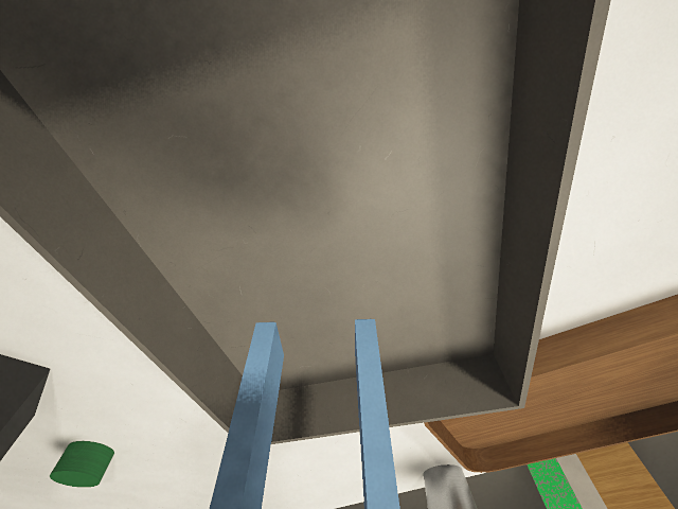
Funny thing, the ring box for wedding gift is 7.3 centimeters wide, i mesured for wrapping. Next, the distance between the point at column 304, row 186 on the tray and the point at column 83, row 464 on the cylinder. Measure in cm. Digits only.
33.8

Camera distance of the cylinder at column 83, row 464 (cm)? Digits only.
28

